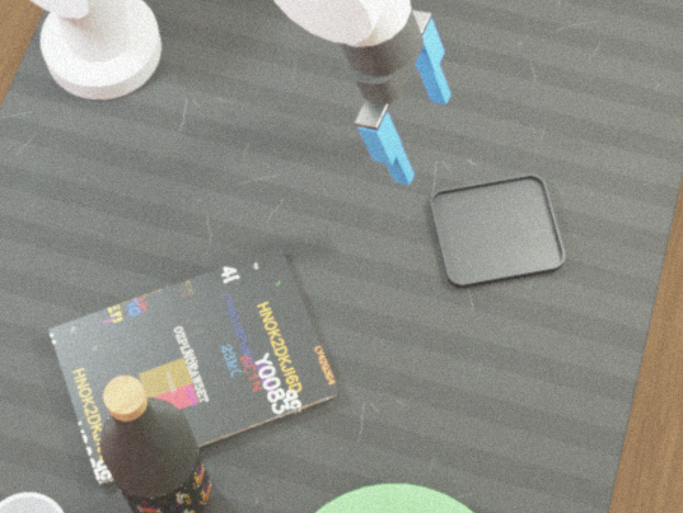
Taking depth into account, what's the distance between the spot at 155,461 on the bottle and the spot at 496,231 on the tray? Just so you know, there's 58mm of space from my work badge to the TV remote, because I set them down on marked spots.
about 473mm

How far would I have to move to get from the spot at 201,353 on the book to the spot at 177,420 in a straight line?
about 231mm

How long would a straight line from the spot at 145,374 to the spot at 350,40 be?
about 402mm

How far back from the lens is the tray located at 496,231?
about 1462mm

